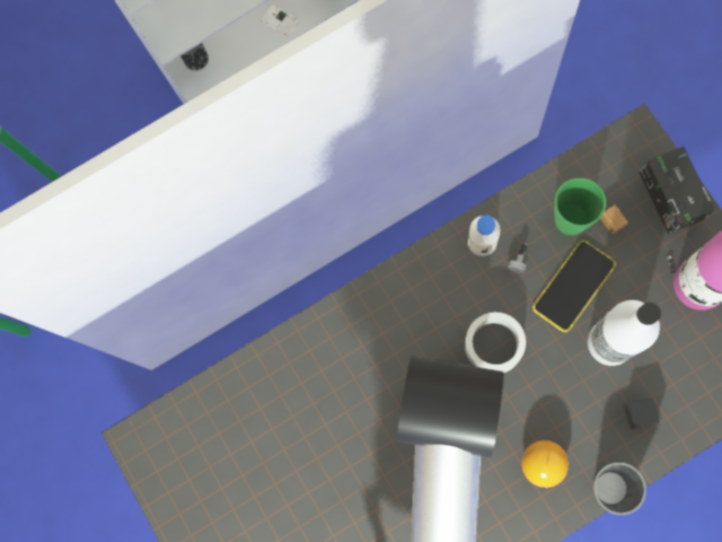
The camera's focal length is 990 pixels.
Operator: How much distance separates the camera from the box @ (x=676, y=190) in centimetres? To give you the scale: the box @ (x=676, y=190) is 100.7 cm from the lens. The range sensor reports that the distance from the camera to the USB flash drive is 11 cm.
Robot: 100.7 cm.
